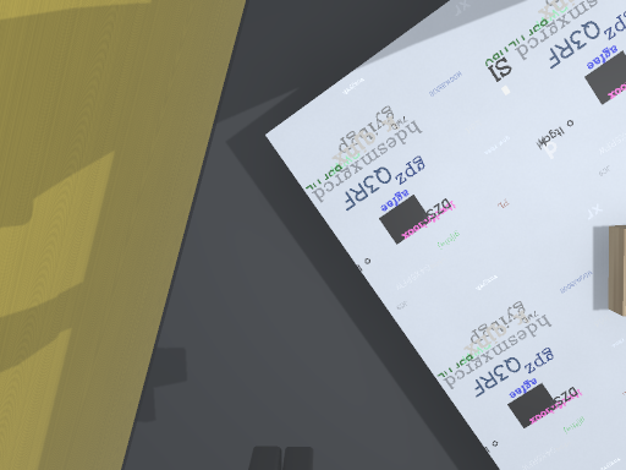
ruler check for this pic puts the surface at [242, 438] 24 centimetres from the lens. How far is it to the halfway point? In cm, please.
That comes to 12 centimetres.
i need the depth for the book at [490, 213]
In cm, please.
18.8 centimetres from the camera.
